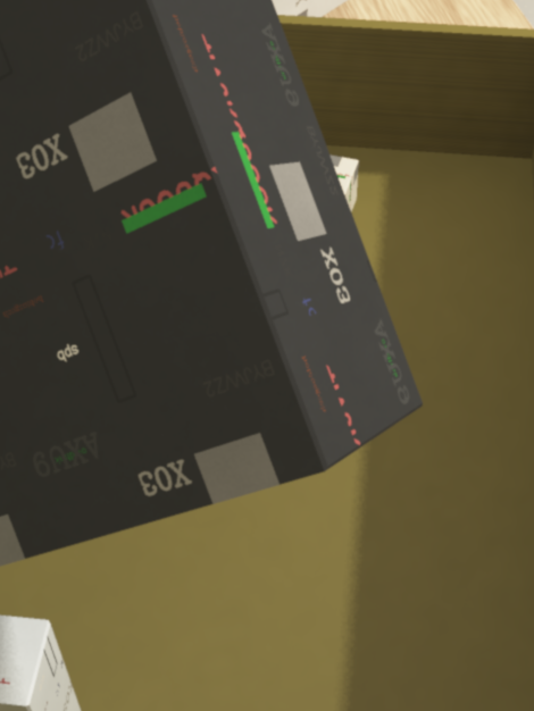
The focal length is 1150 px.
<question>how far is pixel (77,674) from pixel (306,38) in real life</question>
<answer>317 mm</answer>
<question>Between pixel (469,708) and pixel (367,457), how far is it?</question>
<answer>113 mm</answer>
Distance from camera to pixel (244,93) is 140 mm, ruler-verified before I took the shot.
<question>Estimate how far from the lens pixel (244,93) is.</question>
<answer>140 mm</answer>
